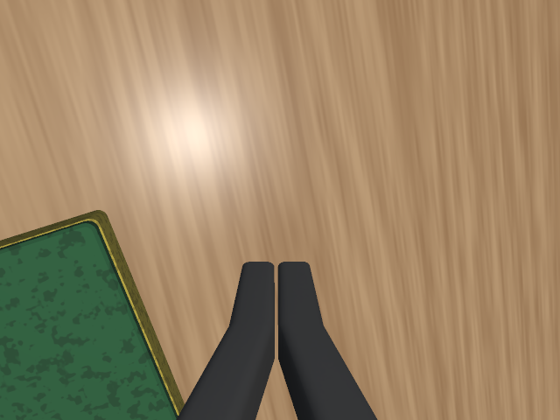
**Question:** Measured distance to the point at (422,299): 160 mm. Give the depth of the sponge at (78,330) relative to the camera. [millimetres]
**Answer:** around 102 mm

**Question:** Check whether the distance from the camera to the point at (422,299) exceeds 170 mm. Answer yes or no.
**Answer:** no

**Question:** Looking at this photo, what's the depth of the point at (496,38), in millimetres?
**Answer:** around 148 mm

